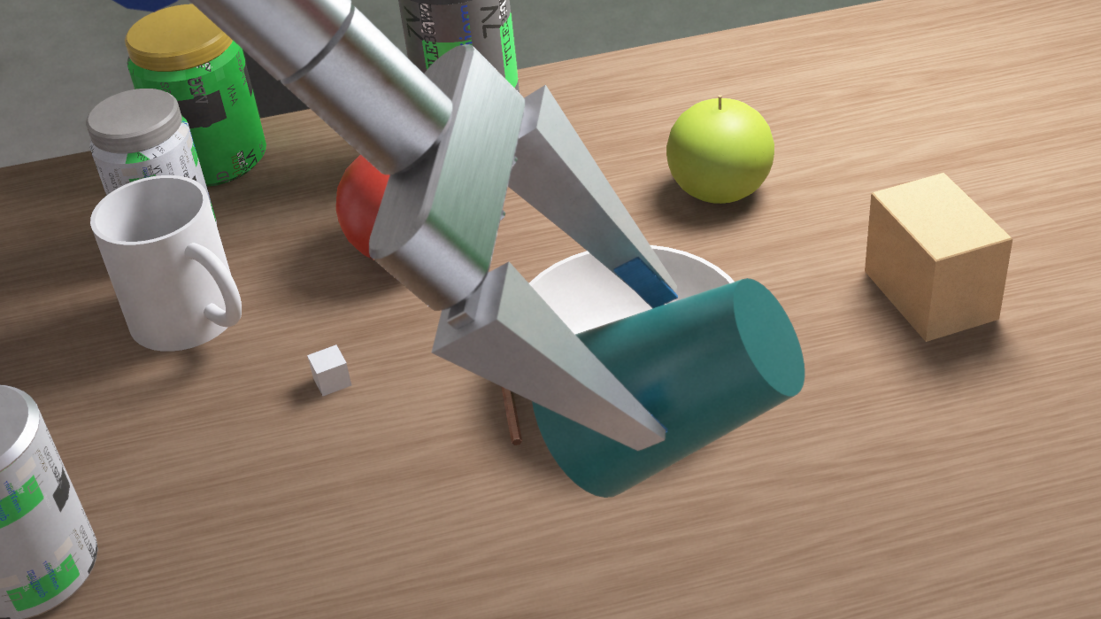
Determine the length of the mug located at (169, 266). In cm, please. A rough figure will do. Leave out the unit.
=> 11
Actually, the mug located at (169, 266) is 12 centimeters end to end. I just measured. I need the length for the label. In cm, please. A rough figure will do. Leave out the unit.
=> 12
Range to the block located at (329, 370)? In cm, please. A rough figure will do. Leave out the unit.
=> 87
